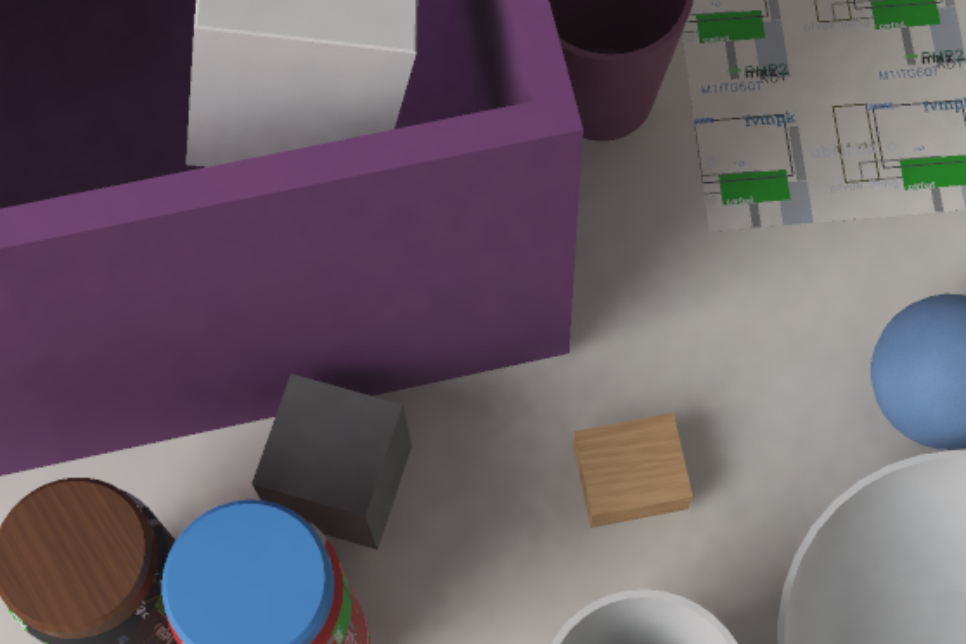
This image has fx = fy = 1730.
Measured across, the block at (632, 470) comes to 4.4 cm.
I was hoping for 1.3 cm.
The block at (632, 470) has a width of 4.4 cm.
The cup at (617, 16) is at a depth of 79.9 cm.
